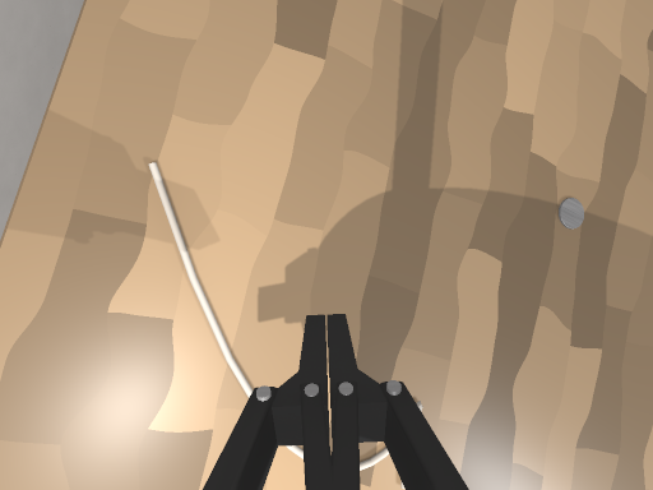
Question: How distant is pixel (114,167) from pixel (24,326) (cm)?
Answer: 8.5 cm.

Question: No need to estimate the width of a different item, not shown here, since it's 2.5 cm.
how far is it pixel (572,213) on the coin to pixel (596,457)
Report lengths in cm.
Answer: 18 cm.

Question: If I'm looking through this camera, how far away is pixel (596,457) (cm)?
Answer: 26.1 cm.

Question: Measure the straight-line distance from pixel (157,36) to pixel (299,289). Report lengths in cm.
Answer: 15.4 cm.

